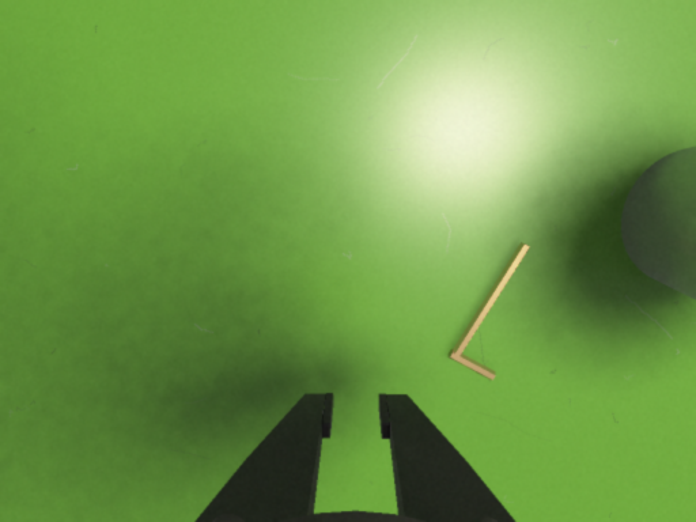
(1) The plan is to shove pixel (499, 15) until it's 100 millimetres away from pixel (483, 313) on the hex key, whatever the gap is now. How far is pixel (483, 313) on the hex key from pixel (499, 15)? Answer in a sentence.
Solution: A straight line from pixel (483, 313) on the hex key to pixel (499, 15) would be 113 millimetres long.
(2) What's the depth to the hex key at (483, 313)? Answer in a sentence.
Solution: In camera coordinates, the hex key at (483, 313) has a depth of 173 millimetres.
